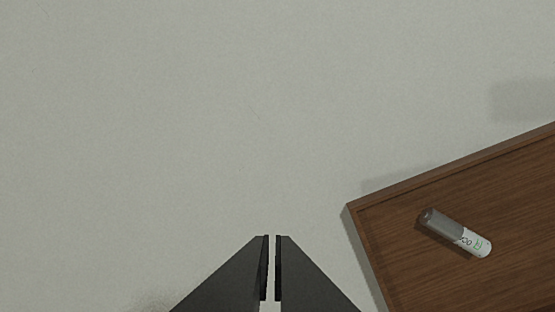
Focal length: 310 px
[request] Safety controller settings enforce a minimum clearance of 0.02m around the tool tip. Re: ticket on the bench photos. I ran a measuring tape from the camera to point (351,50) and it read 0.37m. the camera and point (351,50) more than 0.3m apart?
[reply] yes
